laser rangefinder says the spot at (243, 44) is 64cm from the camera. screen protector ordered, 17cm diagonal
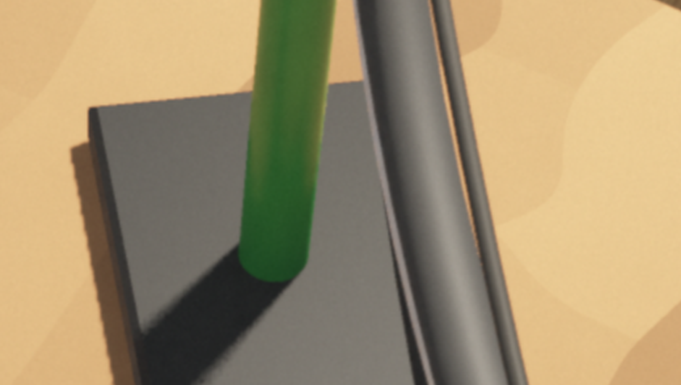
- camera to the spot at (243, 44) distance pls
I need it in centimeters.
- 64cm.
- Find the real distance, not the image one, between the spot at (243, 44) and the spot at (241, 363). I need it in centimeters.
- Approx. 8.8cm.
